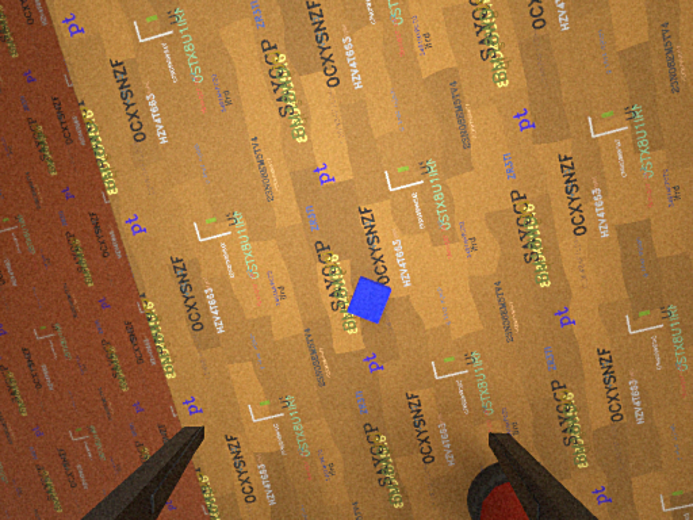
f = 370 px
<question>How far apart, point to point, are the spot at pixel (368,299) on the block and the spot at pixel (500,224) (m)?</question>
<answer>0.147 m</answer>
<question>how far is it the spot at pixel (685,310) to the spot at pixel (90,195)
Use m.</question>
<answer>1.221 m</answer>
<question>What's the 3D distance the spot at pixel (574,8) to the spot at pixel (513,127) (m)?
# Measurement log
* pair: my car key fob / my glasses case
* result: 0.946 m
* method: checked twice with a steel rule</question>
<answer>0.115 m</answer>
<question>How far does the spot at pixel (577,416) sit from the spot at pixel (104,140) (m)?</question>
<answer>0.544 m</answer>
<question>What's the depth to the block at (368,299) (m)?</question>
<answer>0.355 m</answer>
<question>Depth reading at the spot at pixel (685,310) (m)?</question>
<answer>0.363 m</answer>
